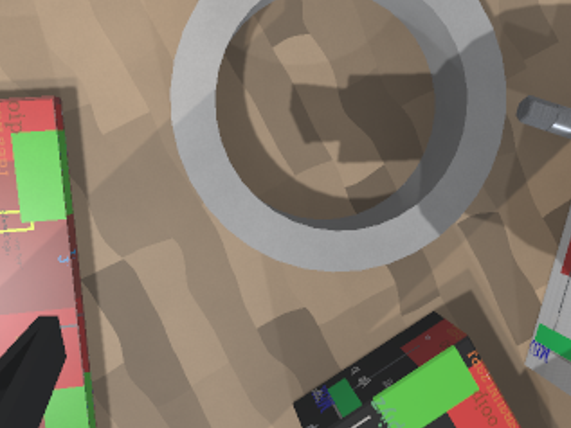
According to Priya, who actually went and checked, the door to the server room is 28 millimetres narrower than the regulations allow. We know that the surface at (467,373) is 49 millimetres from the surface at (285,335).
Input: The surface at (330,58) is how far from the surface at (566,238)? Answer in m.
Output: 0.086
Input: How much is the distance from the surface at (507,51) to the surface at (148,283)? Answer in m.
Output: 0.118
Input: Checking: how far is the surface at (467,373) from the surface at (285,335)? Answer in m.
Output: 0.049
